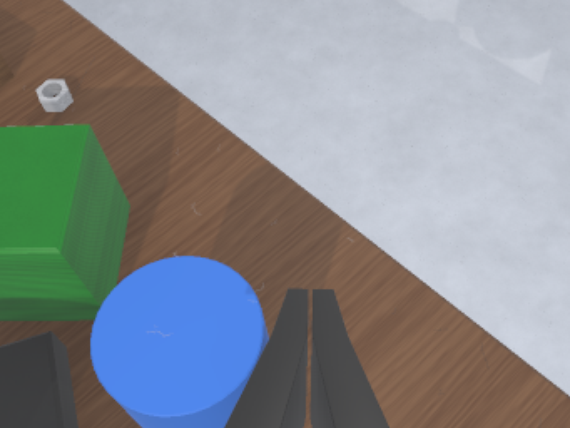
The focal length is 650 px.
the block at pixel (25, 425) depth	20 centimetres
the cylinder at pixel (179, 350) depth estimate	16 centimetres
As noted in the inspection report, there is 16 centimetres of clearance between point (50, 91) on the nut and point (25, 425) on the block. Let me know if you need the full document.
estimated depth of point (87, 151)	22 centimetres
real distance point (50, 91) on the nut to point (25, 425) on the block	16 centimetres
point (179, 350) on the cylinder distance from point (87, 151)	9 centimetres
